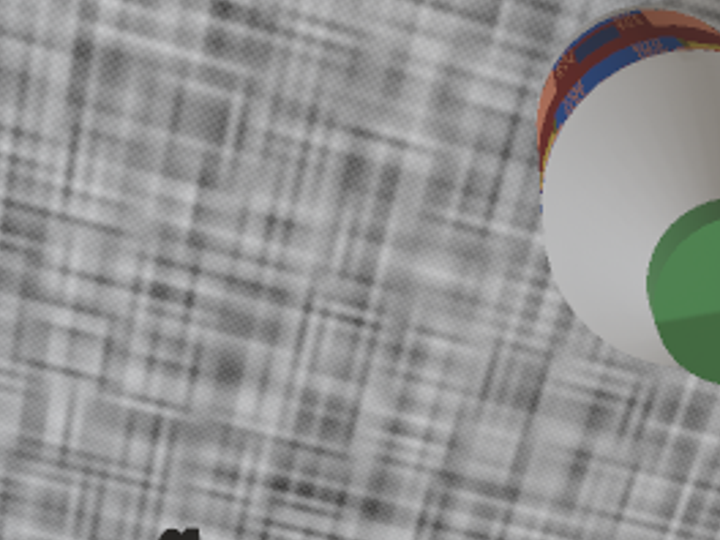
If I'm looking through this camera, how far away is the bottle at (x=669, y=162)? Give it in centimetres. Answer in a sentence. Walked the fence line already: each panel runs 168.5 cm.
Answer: It's roughly 23.3 cm from the lens.
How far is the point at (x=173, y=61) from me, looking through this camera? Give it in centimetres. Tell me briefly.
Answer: Approximately 39.5 cm.
